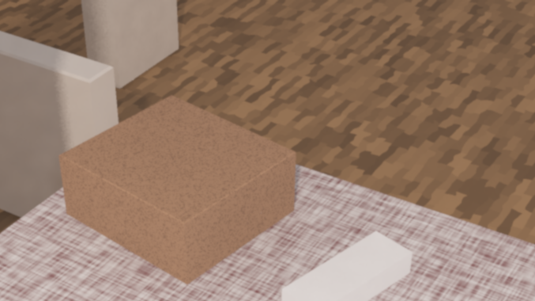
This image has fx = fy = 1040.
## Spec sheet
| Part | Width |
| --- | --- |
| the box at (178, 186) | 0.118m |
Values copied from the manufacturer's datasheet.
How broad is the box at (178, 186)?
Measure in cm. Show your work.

True size ≈ 11.8 cm, as given
So the width is 11.8 cm.
